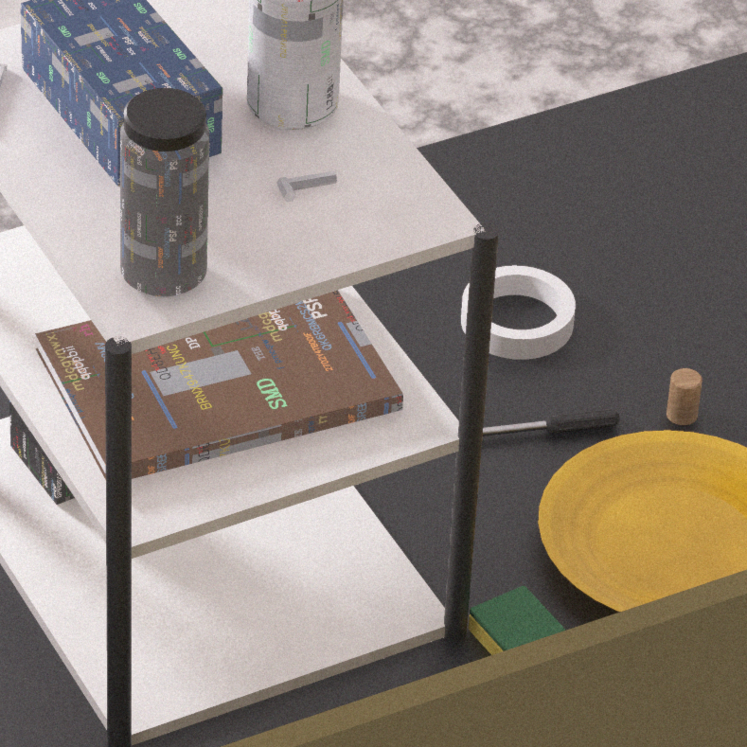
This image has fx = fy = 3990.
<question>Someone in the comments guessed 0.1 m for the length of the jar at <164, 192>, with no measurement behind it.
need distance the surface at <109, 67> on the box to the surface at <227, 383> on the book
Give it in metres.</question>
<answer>0.28</answer>
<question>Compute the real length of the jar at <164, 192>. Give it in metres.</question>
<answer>0.16</answer>
